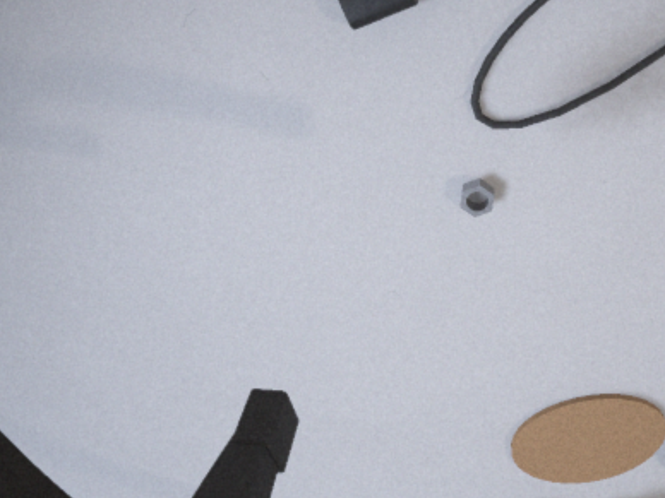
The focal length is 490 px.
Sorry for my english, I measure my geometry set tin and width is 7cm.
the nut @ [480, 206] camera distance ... 19cm
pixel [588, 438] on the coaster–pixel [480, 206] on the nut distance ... 18cm
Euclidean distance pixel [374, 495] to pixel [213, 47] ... 34cm
